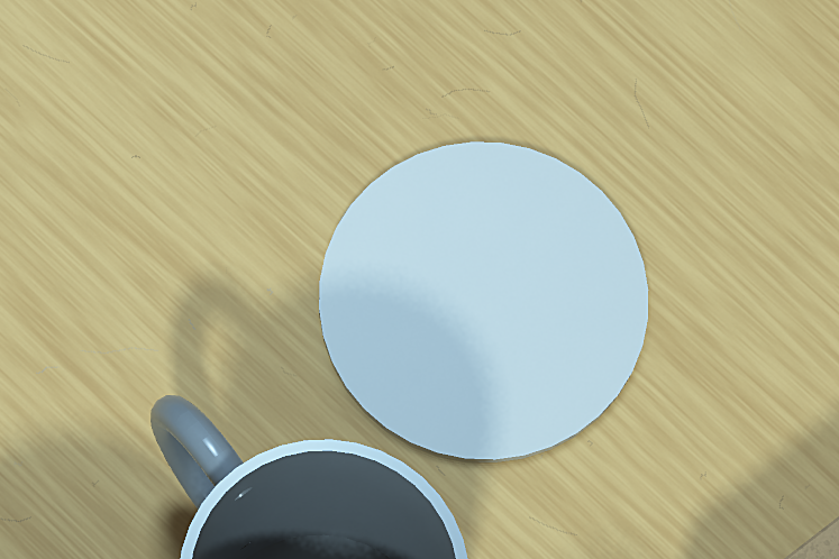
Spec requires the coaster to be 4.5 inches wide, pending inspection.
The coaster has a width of 3.8 inches.
